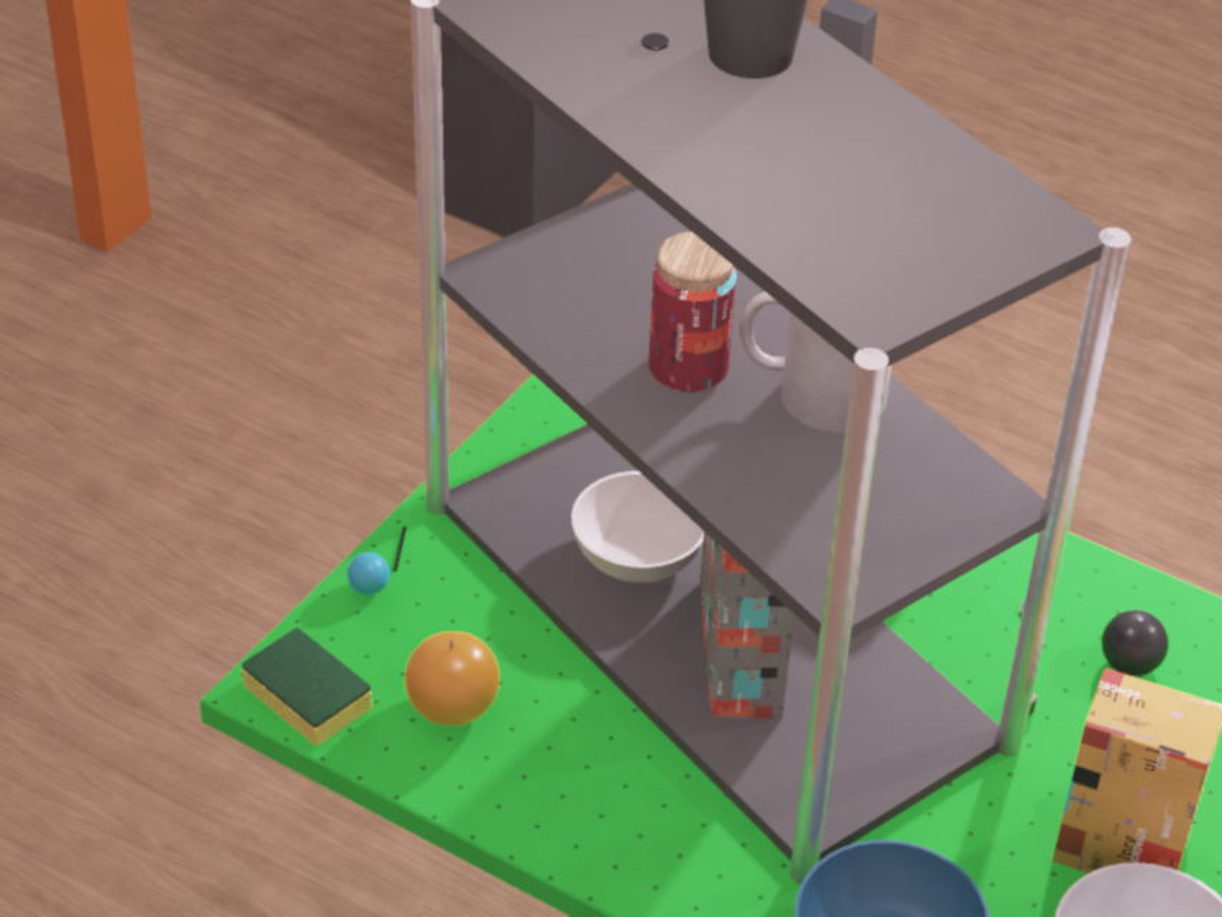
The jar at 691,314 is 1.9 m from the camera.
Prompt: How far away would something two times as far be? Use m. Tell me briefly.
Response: Going by the figure you gave, it's 3.8 m.

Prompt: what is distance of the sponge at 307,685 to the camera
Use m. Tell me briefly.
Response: Depth: 2 m.

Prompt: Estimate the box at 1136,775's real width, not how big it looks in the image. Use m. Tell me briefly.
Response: 0.1 m wide.

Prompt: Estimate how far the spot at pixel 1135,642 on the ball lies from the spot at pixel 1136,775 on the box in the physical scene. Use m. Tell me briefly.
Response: 0.2 m

